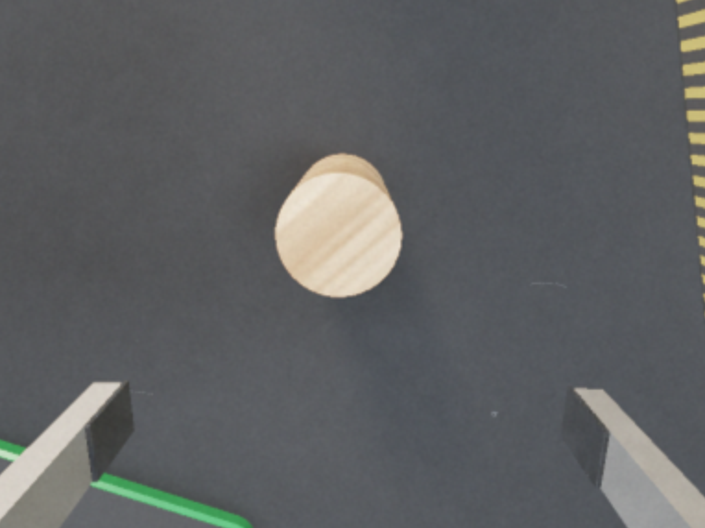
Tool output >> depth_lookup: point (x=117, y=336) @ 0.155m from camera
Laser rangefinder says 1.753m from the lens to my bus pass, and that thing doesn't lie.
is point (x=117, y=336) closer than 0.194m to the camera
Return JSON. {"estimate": true}
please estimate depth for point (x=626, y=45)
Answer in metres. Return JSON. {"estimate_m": 0.136}
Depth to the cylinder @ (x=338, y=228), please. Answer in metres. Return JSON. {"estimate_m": 0.101}
